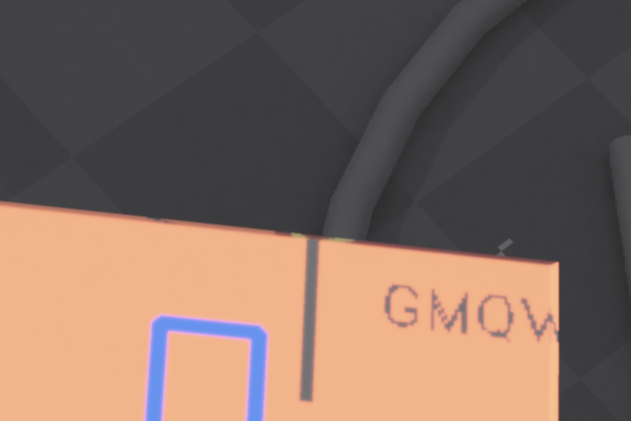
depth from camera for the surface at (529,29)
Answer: 0.451 metres
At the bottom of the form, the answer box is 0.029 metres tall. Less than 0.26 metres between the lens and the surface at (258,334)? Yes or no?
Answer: Yes
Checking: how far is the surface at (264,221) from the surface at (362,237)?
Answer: 0.014 metres
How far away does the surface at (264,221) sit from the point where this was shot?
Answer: 0.43 metres
